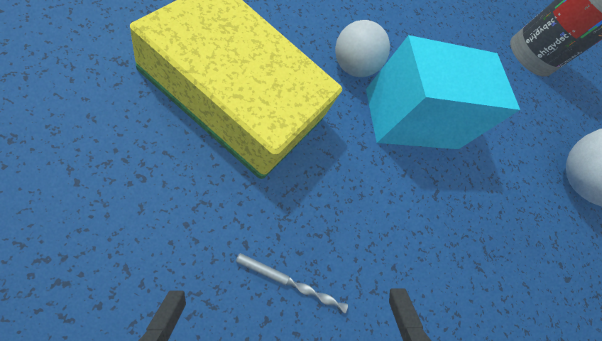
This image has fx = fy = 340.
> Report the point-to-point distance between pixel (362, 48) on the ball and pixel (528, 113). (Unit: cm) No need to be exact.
about 19 cm
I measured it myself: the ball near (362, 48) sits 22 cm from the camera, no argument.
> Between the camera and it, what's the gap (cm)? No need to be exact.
22 cm
